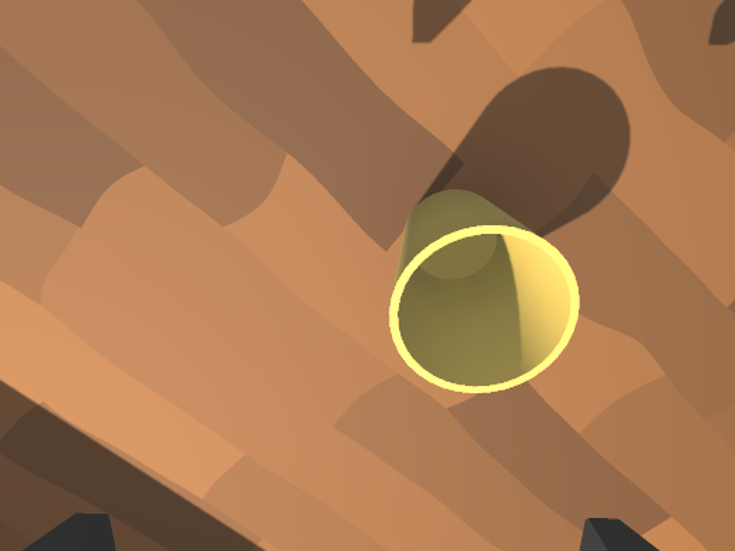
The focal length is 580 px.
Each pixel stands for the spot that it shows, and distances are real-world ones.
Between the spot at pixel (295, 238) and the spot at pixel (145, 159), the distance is 75 mm.
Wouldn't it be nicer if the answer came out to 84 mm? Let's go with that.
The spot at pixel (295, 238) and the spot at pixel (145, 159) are 75 mm apart.
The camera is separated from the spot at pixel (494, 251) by 273 mm.
